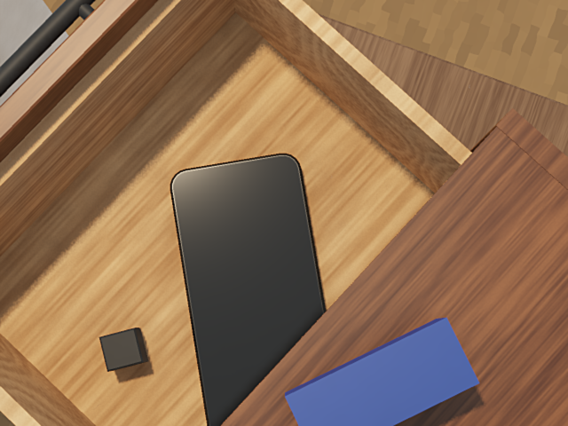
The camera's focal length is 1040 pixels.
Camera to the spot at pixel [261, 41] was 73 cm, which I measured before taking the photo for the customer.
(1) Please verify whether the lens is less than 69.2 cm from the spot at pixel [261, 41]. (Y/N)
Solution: N
